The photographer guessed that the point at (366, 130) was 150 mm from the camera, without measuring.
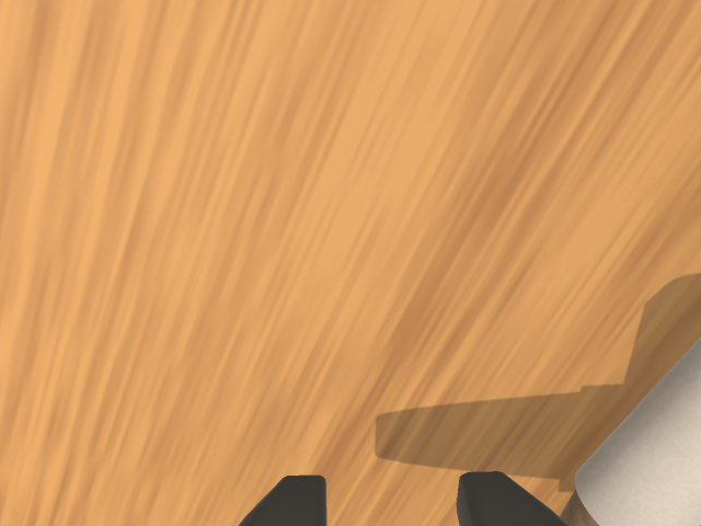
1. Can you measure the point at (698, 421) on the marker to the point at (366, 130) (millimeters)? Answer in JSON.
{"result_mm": 65}
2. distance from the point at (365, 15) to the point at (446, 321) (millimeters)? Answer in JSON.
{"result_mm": 48}
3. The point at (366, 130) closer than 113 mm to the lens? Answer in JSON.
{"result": true}
